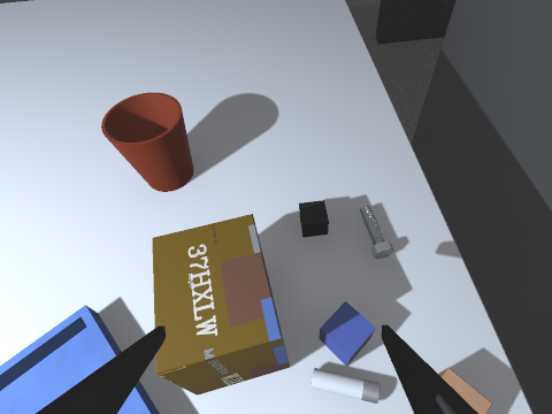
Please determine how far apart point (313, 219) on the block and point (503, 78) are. 57.8 cm
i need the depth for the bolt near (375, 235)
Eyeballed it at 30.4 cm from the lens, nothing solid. 32.3 cm
